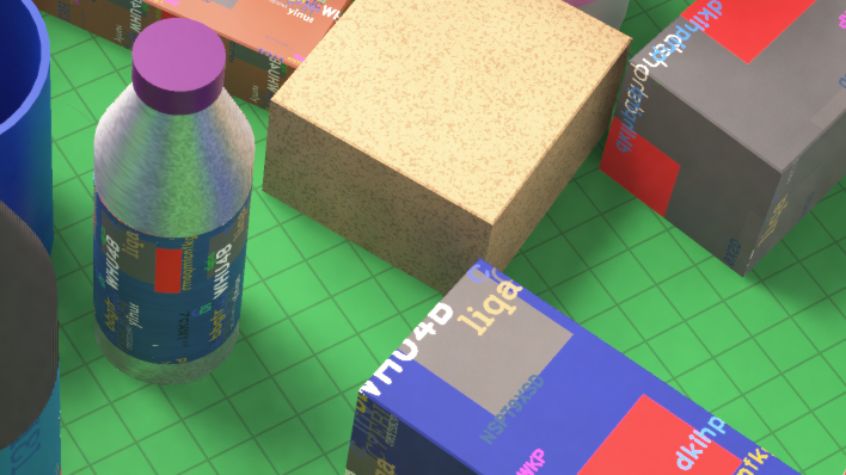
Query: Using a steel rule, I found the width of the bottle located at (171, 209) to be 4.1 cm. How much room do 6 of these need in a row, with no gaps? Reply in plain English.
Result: Going by the figure you gave, it's 24.6 cm.
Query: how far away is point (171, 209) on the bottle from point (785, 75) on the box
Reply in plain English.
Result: I get 19.7 cm.
